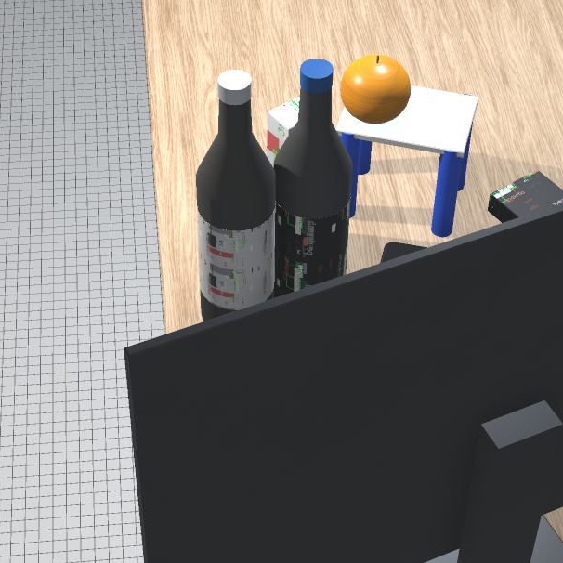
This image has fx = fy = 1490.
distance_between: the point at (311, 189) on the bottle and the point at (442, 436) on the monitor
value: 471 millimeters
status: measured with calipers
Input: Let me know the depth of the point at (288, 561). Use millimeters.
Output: Approx. 1328 millimeters.
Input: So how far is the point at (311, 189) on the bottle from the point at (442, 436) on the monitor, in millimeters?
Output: 471 millimeters.
